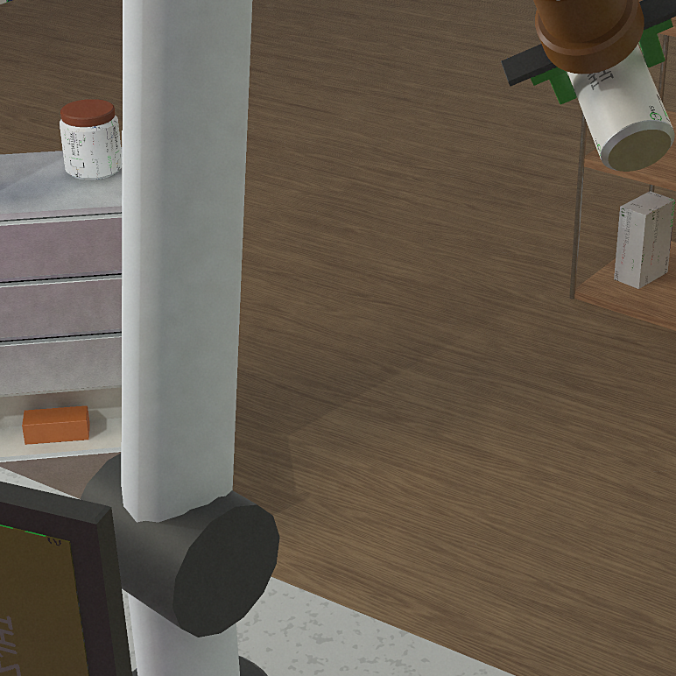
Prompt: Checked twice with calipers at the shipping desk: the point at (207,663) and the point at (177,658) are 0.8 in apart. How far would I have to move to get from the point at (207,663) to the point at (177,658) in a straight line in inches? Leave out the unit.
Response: 0.8

